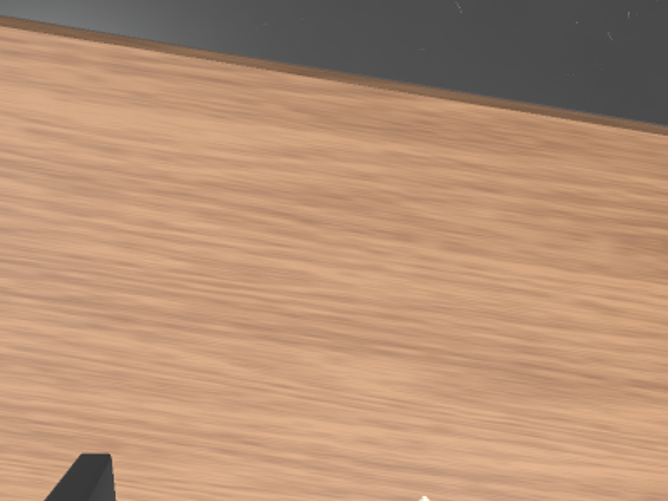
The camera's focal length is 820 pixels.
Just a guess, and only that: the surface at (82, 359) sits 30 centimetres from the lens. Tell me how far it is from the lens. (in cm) 21.9
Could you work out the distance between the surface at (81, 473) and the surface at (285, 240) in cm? 10.1
